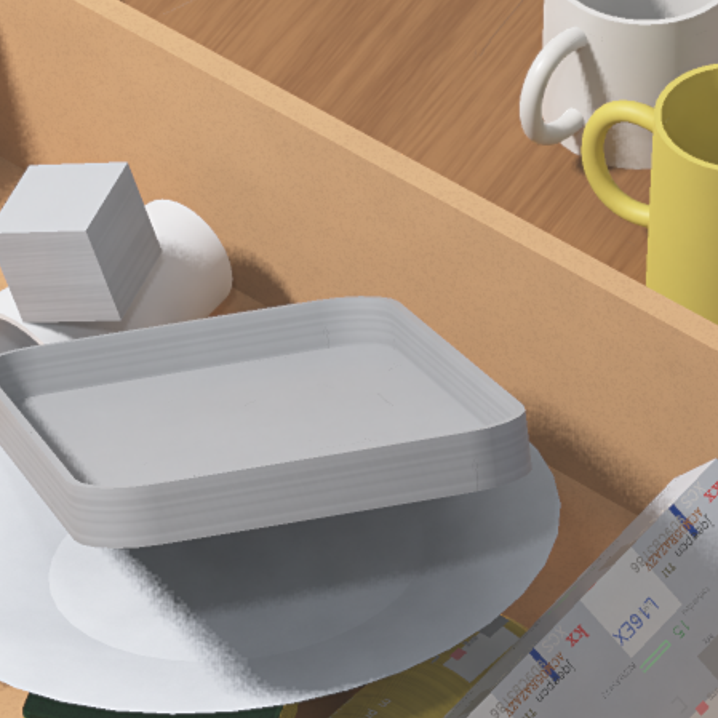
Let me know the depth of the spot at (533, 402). About 276 centimetres.
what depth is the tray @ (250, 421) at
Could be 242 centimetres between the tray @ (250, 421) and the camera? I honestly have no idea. About 259 centimetres.
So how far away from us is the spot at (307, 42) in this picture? About 299 centimetres.
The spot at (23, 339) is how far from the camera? About 280 centimetres.
